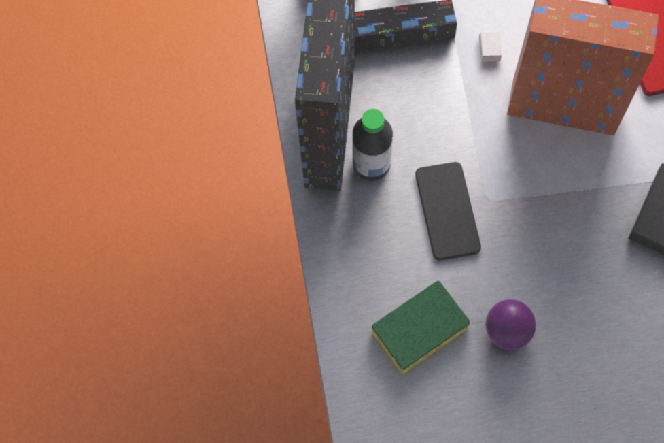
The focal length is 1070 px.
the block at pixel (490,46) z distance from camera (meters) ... 1.62
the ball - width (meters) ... 0.06
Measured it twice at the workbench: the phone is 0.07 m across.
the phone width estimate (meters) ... 0.07
